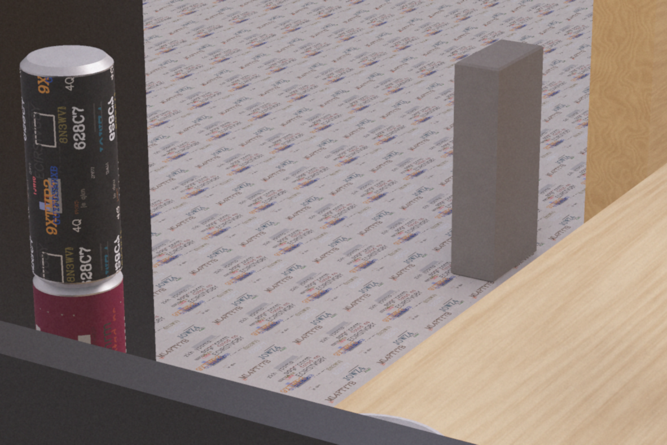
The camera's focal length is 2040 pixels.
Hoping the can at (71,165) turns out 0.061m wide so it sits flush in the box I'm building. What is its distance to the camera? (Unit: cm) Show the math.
Actual size ~ 5.2 cm
Opposite edges: (26, 168), (117, 164)
Size in pixels = sqrt((117 - 26)**2 + (168 - 164)**2) = 91 px
Depth = focal length * actual size / size in pixels = 2040 * 5.2 / 91 = 116.6 cm
